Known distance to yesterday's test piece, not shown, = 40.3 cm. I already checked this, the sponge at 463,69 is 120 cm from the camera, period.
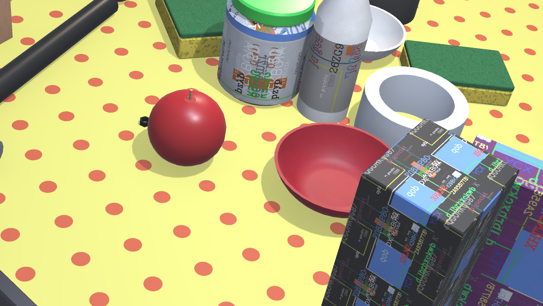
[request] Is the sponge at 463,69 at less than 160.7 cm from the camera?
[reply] Yes
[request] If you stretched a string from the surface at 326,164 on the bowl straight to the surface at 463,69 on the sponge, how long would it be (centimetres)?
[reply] Approx. 30.4 cm
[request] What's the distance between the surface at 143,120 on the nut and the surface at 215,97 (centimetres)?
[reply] Approx. 11.6 cm
